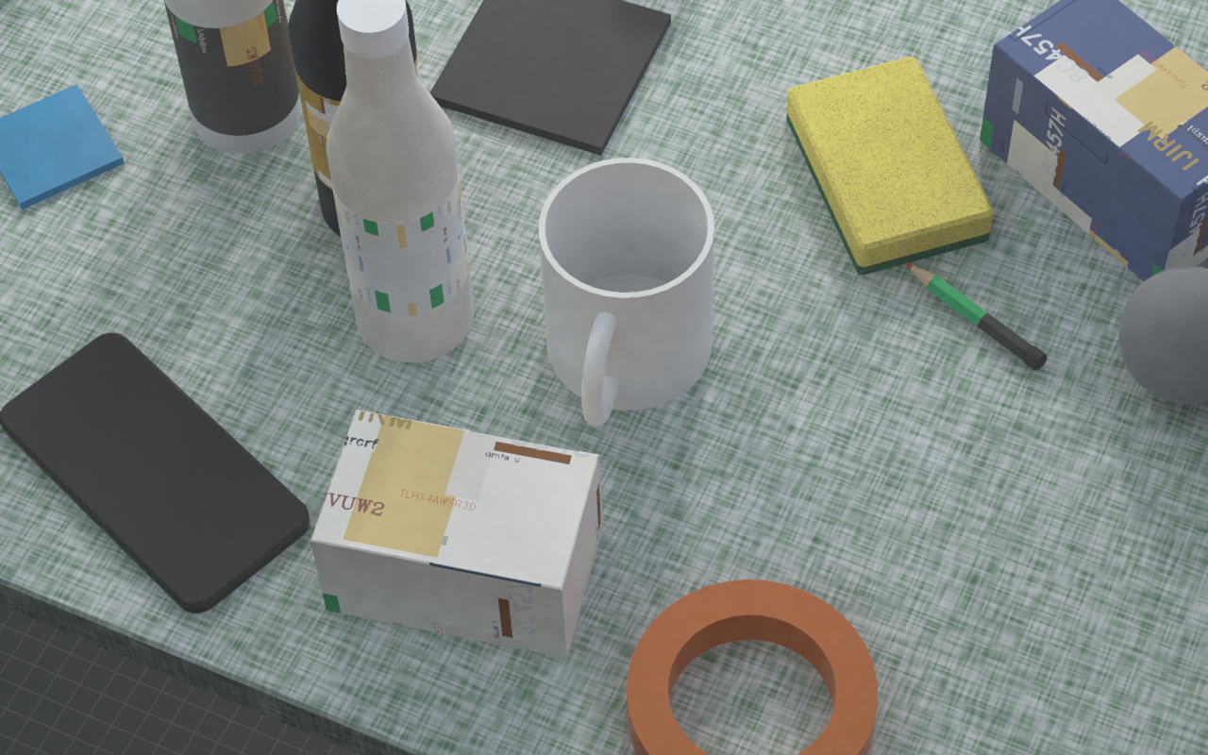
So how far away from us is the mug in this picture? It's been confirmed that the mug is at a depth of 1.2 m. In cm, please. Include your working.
Depth ≈ 120.0 cm (as stated)
No estimate is needed, so the answer is 120.0 cm.
